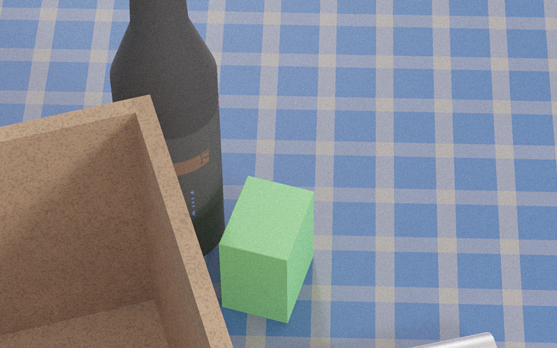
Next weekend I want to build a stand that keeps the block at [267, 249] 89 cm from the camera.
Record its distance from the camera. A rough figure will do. about 106 cm
